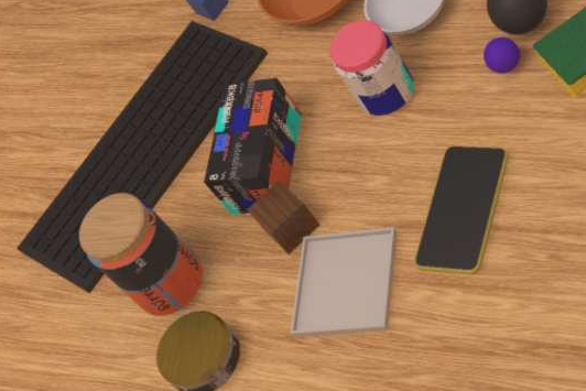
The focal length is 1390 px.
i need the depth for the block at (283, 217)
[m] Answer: ~1.48 metres
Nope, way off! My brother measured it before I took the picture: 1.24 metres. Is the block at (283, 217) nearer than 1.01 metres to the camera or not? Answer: no
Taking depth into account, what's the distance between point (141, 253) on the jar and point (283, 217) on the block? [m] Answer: ~0.13 metres
